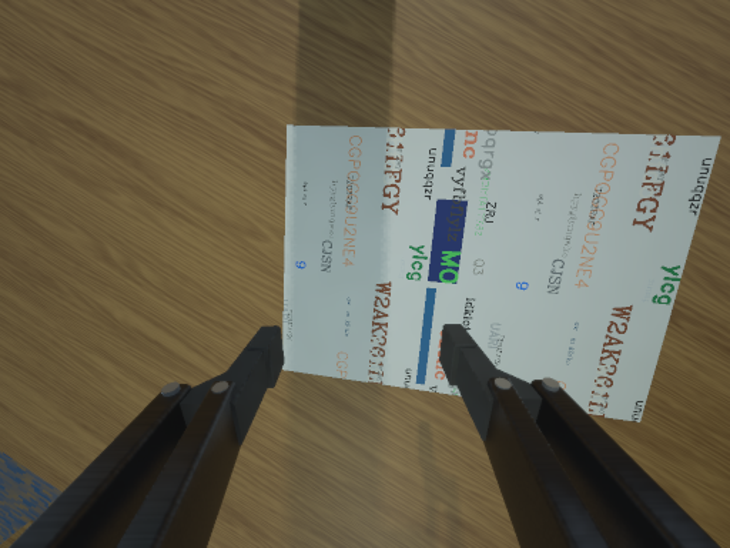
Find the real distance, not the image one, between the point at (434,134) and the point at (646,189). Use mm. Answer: 150 mm.
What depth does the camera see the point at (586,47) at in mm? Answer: 179 mm.
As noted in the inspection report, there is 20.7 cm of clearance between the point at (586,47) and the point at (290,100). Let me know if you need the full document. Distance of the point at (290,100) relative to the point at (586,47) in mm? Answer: 207 mm.
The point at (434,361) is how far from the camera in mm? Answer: 229 mm.
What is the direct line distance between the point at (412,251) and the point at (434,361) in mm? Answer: 95 mm.
